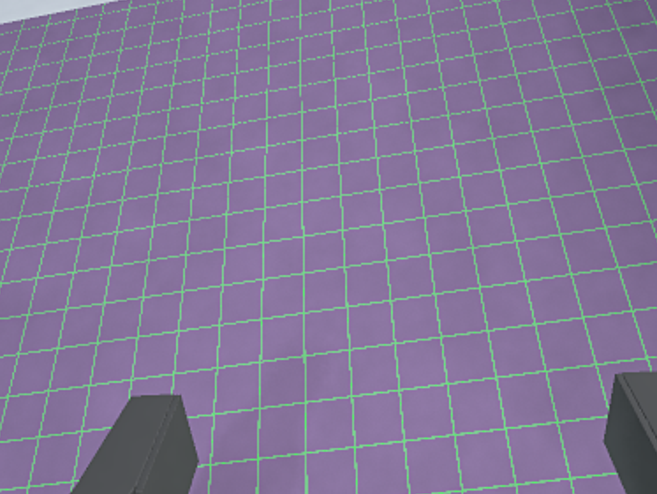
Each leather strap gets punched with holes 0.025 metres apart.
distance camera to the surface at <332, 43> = 0.546 metres
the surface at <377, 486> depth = 0.359 metres
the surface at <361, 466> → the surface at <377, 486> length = 0.015 metres
